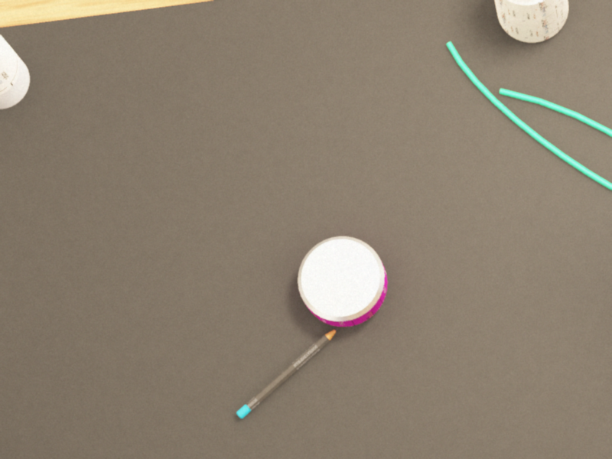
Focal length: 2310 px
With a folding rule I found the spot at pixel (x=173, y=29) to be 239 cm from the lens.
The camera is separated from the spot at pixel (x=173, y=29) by 239 cm.
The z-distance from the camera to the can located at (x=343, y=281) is 226 cm.
